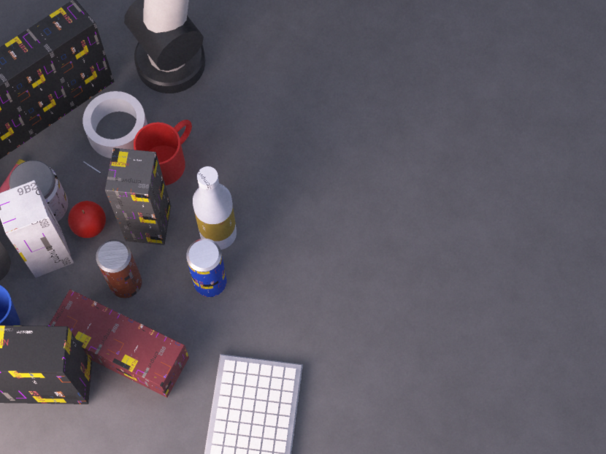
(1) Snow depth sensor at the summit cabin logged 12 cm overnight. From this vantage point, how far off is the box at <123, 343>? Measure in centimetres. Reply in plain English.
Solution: The depth is 173 cm.
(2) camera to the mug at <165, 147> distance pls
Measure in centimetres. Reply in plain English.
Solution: It's about 193 cm away.
